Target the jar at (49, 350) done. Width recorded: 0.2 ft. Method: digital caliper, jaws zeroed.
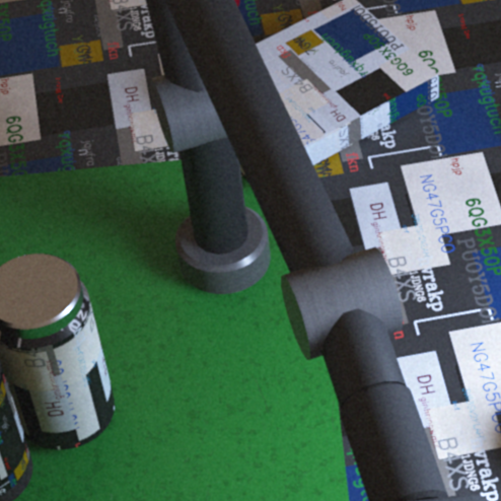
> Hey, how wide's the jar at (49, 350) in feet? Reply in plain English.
From what you told me, 0.2 ft.
